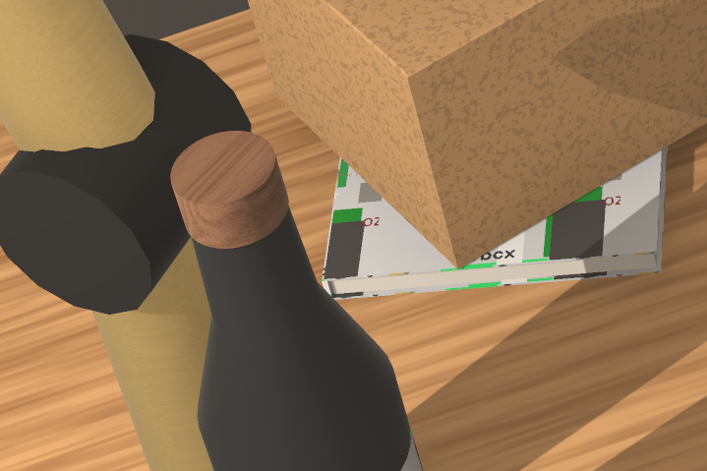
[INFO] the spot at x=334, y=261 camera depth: 127.9 centimetres
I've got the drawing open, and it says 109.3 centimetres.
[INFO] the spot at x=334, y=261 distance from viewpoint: 109.3 centimetres
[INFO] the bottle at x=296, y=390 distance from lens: 87 centimetres
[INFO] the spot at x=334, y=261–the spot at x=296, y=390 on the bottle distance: 22.6 centimetres
